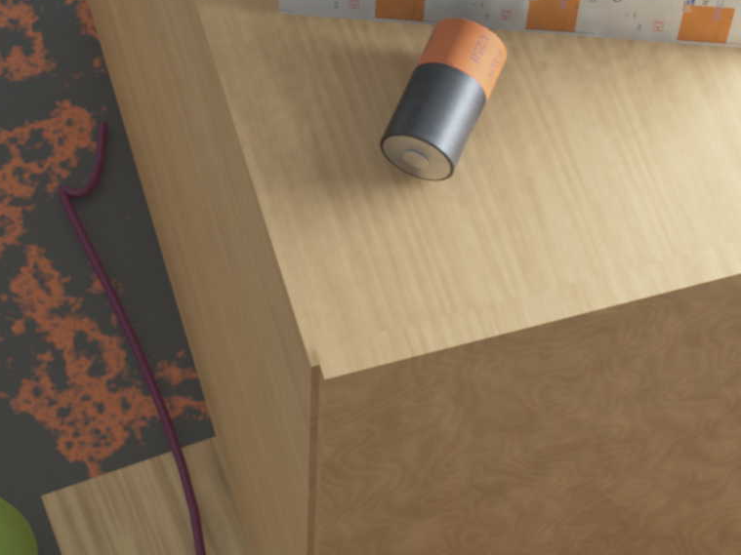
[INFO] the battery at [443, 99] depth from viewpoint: 1.095 m
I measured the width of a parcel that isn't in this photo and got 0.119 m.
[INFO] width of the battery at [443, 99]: 0.032 m
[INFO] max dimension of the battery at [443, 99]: 0.068 m
